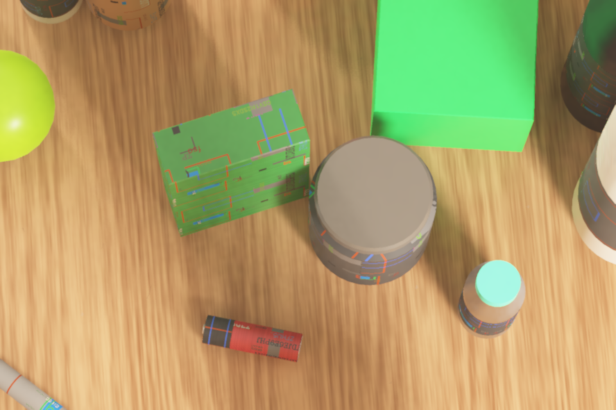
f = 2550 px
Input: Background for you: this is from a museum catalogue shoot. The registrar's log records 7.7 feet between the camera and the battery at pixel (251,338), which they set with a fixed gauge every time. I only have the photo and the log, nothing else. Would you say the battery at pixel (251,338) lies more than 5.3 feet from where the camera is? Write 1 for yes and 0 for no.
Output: 1
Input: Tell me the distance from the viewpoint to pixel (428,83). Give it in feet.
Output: 7.5 feet.
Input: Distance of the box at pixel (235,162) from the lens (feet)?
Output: 7.1 feet.
